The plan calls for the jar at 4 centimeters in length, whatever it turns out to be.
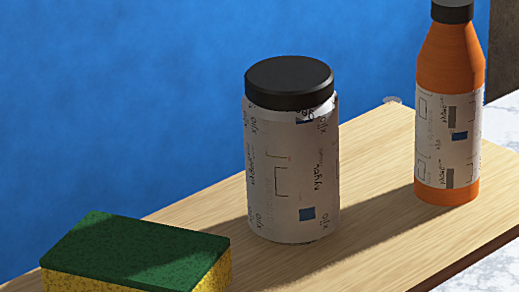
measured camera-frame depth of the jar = 89 centimeters.
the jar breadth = 7 centimeters.
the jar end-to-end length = 13 centimeters.
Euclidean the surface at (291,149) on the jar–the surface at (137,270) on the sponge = 13 centimeters.
